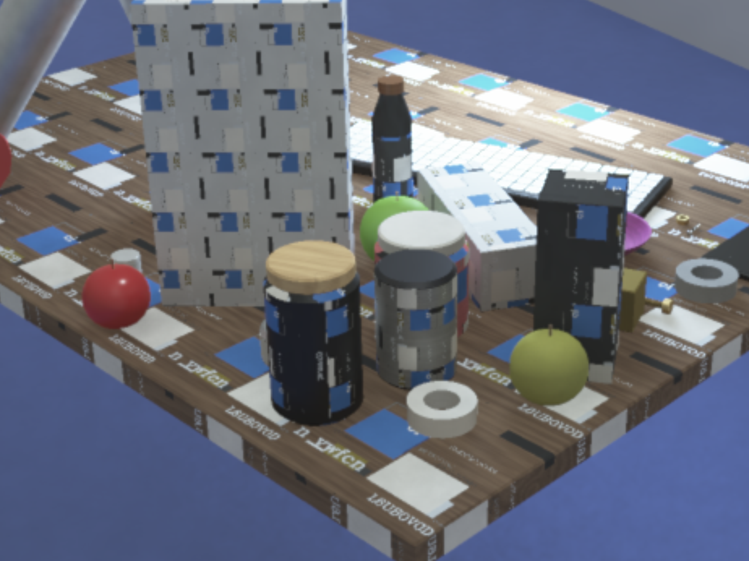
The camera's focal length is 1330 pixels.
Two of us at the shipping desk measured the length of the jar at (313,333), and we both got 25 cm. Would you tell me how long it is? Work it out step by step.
Physical span ≈ 25.0 cm (from the question)
So the length is 25.0 cm.
